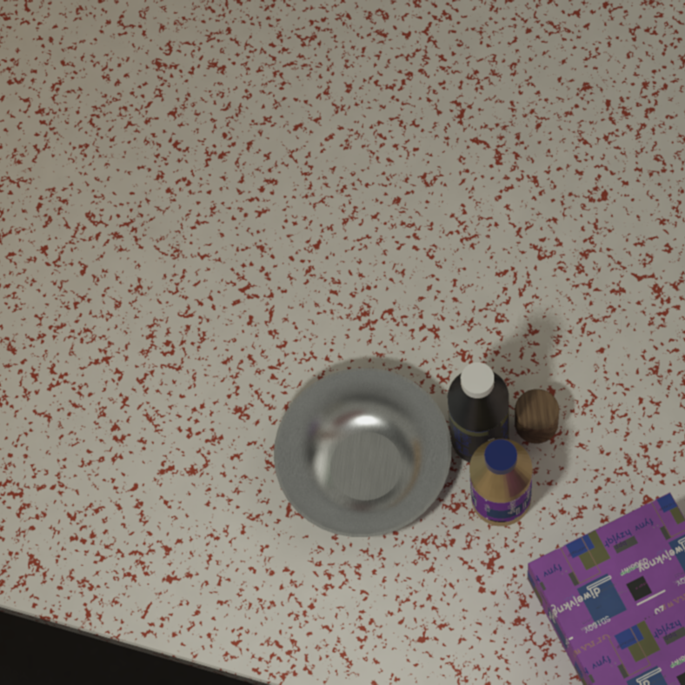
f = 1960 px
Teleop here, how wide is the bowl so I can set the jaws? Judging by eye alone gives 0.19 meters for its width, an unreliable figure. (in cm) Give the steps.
Depth ≈ 189.0 cm
Opposite edges: (274, 452), (450, 452)
Size in the image = 450 - 274 = 176 px
True size = depth · size in the image / focal length = 189.0 · 176 / 1960 = 17.0 cm
